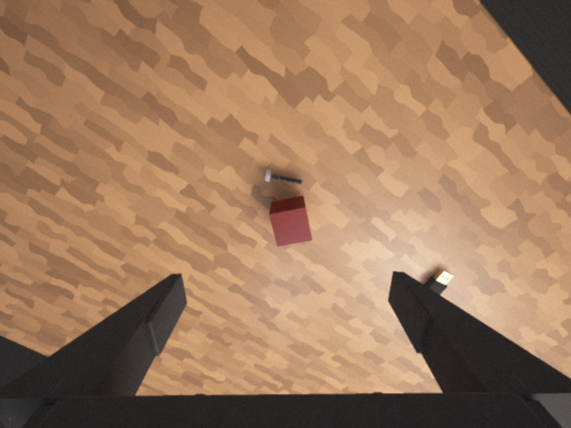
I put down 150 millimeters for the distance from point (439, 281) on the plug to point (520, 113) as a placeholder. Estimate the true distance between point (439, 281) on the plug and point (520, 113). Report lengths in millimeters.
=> 153 millimeters
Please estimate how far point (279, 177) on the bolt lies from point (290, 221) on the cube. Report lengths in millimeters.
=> 38 millimeters
